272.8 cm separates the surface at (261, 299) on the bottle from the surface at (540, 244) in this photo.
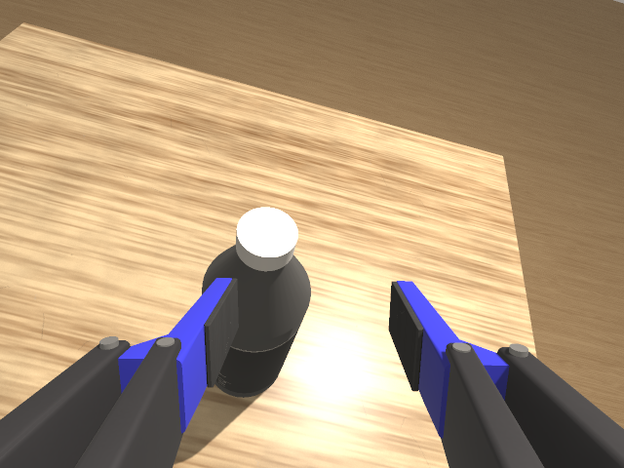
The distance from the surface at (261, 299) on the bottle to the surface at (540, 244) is 272.8 cm.
